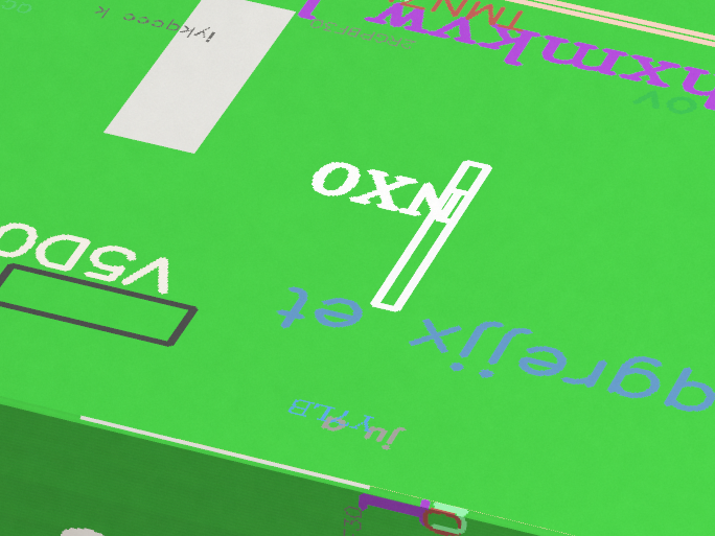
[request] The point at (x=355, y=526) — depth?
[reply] Roughly 95 centimetres.
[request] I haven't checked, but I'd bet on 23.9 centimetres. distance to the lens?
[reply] Roughly 95 centimetres from the viewpoint.
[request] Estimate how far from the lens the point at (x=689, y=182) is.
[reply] About 101.2 centimetres.
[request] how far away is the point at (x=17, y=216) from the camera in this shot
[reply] Somewhere near 99.8 centimetres.
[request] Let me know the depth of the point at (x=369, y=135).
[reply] Roughly 102 centimetres.
